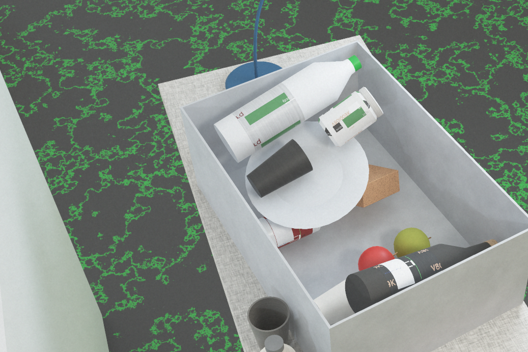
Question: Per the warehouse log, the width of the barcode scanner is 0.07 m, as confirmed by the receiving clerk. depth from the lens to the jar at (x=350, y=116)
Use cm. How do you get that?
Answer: Actual span ~ 6.9 cm
Opposite edges: (340, 101), (361, 131)
Apparent span = sqrt((361 - 340)**2 + (131 - 101)**2) = 37 px
Focal length ~ 860 px
Distance from the camera = focal length * actual span / apparent span = 860 * 6.9 / 37 = 160.4 cm
